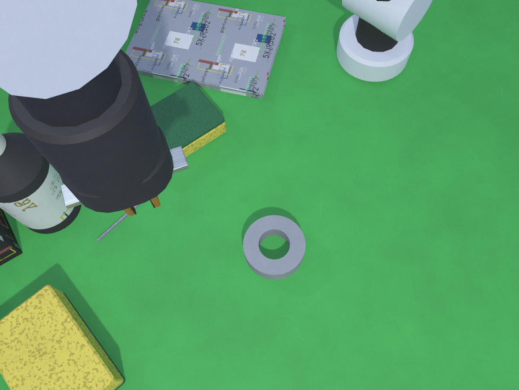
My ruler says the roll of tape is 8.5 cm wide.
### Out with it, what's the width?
8.5 cm

